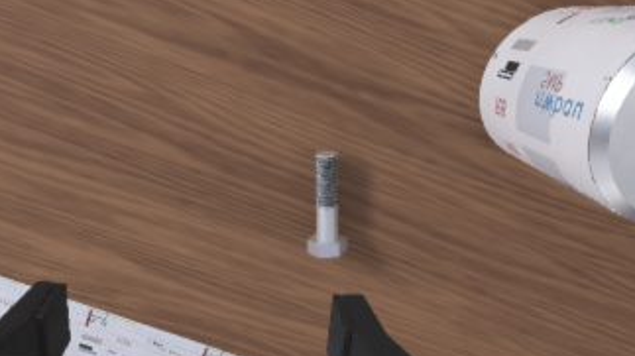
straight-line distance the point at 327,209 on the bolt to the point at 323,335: 3 inches
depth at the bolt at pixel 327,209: 12 inches
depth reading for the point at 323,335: 13 inches
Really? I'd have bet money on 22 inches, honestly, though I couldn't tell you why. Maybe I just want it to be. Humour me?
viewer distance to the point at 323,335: 13 inches
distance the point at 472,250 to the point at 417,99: 4 inches
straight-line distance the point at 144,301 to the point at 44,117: 5 inches
